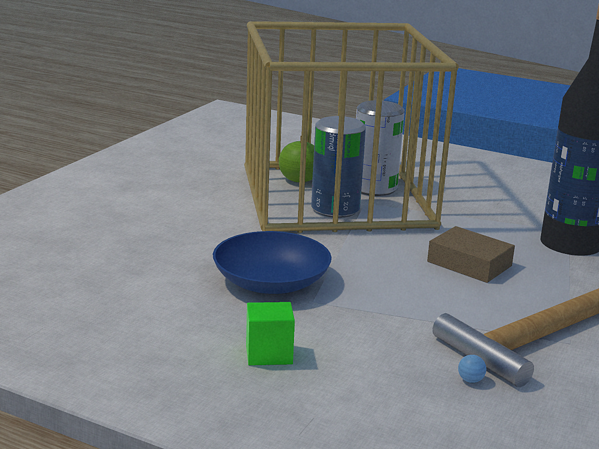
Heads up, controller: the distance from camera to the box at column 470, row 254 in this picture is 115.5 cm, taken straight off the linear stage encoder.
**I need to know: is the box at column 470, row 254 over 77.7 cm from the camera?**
Yes

